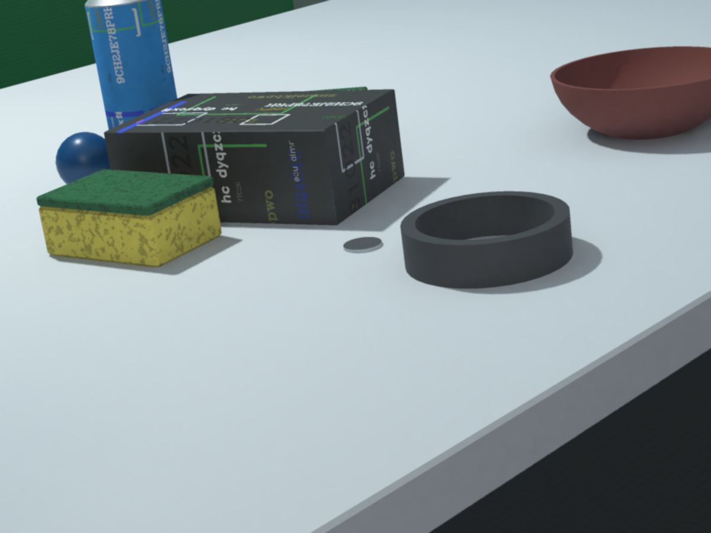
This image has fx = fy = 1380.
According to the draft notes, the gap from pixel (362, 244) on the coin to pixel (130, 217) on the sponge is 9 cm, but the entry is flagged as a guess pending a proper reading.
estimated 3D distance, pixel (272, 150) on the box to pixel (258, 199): 4 cm
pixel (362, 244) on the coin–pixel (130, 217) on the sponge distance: 14 cm
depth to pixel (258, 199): 86 cm
